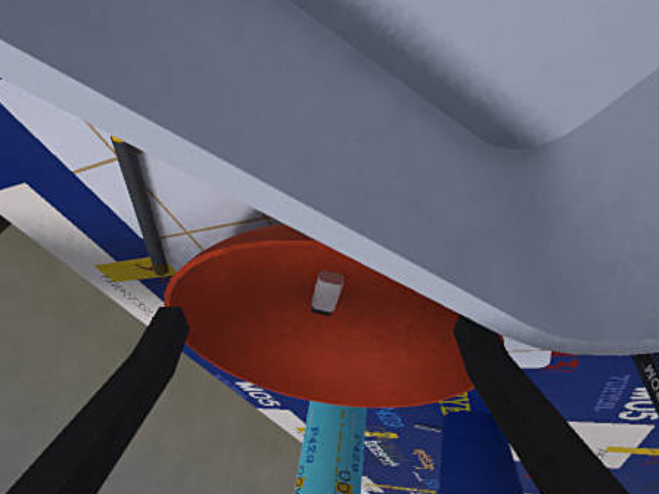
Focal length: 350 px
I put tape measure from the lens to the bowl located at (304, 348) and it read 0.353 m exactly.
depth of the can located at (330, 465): 0.35 m.
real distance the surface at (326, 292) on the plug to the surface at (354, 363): 0.108 m.
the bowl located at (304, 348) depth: 0.353 m.
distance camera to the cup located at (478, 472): 0.419 m.
